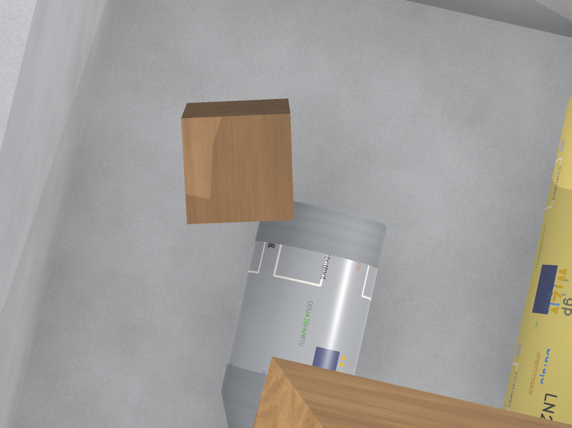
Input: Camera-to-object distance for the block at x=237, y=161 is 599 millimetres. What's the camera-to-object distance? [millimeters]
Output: 599 millimetres.
